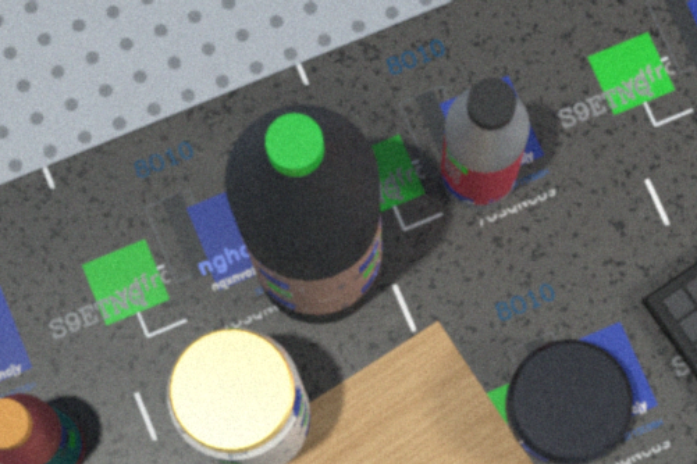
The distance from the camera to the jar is 103.8 centimeters.
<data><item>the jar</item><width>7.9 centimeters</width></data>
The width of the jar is 7.9 centimeters.
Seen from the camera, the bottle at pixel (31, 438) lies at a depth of 105.6 centimeters.
